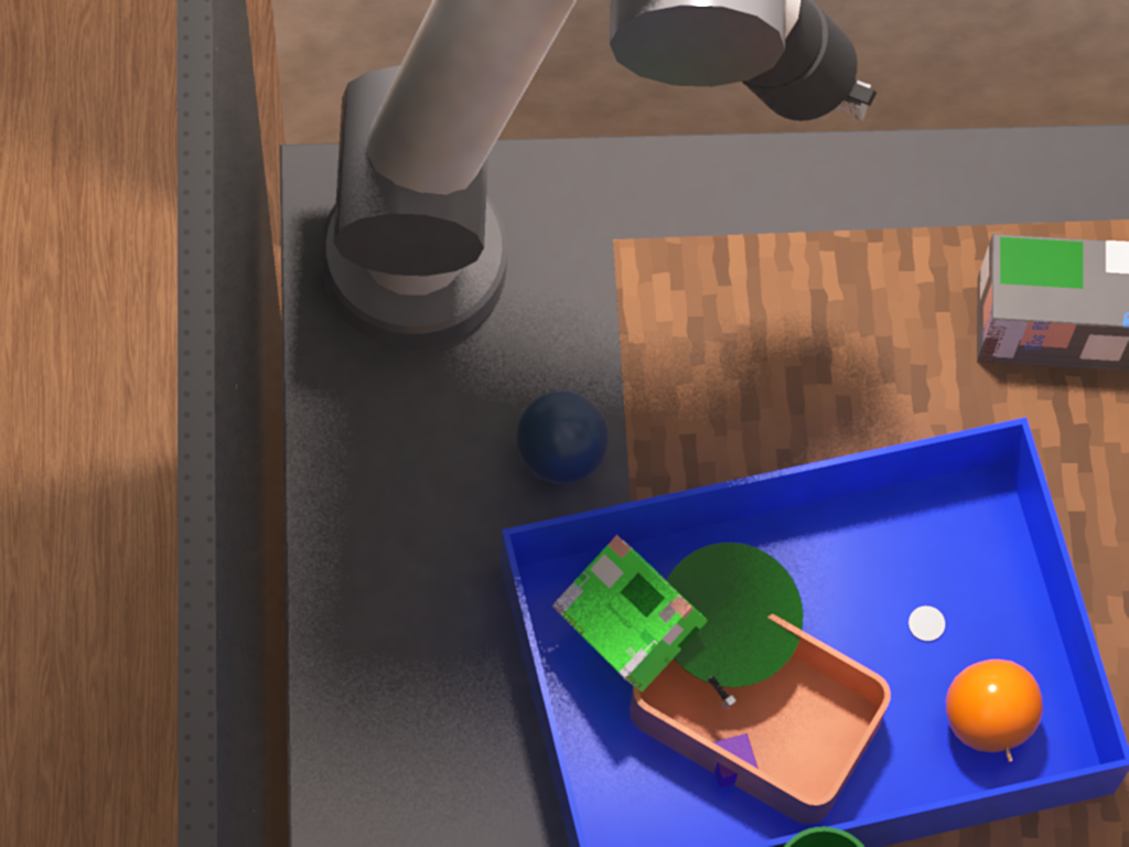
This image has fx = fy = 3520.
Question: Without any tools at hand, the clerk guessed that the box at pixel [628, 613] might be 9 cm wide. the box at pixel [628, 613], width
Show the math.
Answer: Distance ~ 242.0 cm
Opposite edges: (584, 571), (674, 657)
Size in the image = sqrt((674 - 584)**2 + (657 - 571)**2) = 124 px
Real size = distance * size in the image / focal length = 242.0 * 124 / 3520 = 8.5 cm
